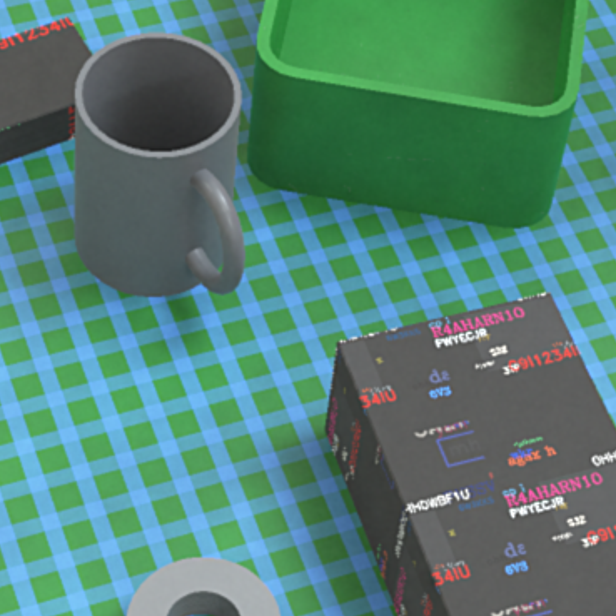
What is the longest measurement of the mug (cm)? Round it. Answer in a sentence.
The span of the mug along its longest direction is 12 cm.
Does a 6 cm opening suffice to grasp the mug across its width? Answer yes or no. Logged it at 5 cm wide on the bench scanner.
yes
